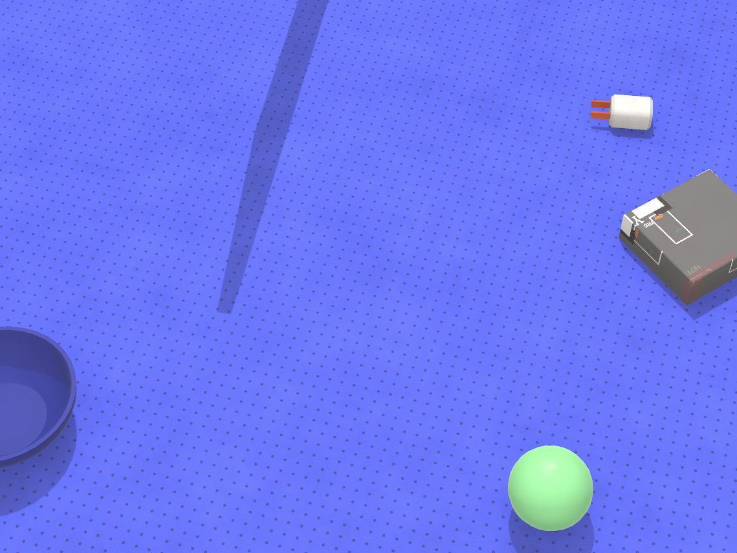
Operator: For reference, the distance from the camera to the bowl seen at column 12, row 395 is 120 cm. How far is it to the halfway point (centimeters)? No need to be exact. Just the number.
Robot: 60
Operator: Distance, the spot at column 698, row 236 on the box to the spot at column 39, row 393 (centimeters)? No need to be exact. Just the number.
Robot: 60
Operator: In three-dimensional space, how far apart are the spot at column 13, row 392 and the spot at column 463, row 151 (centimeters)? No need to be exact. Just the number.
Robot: 49
